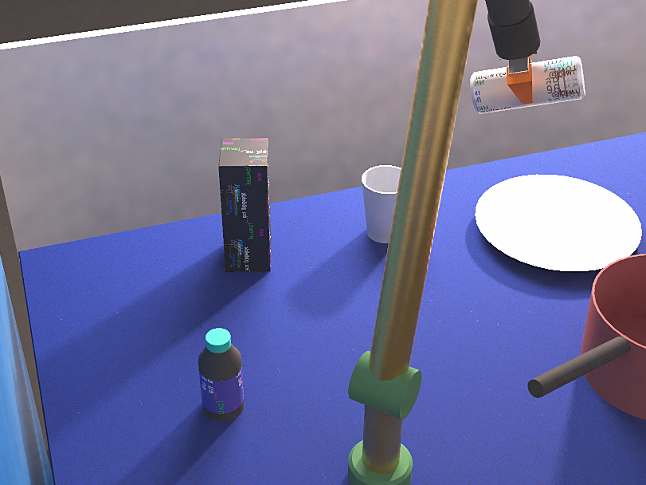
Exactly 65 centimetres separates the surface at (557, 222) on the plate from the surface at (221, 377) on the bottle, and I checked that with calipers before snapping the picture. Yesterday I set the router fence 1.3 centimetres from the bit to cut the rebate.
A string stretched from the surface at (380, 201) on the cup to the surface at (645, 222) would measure 43.8 centimetres.
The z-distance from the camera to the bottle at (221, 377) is 121.4 centimetres.
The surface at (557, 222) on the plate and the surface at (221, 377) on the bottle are 65 centimetres apart.
